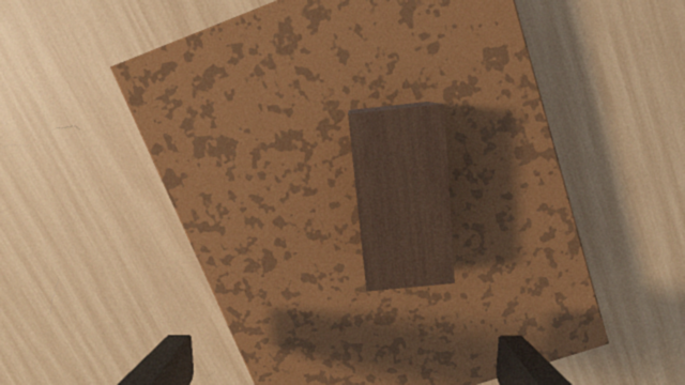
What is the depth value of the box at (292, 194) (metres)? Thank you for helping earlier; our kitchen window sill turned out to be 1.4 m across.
0.14 m
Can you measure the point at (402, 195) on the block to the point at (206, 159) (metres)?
0.061 m
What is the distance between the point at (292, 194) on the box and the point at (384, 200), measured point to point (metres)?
0.036 m
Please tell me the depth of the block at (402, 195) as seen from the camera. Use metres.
0.114 m
